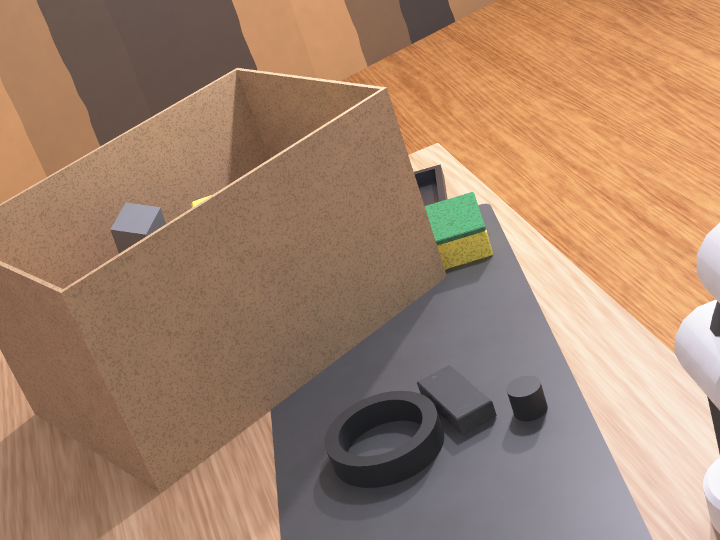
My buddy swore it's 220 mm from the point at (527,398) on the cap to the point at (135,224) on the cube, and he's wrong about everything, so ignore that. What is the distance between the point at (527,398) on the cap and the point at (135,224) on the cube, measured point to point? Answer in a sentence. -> It comes to 462 mm.
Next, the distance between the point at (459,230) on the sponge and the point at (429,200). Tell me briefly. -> Around 168 mm, point to point.
